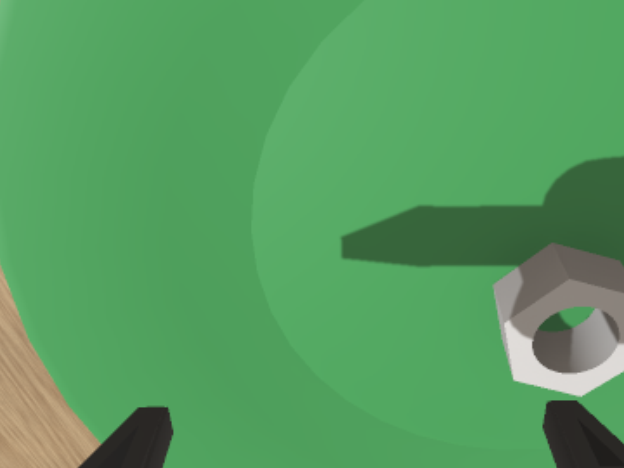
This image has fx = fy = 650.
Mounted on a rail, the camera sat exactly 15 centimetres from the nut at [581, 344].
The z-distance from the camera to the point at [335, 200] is 14 centimetres.
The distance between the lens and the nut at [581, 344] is 15 centimetres.
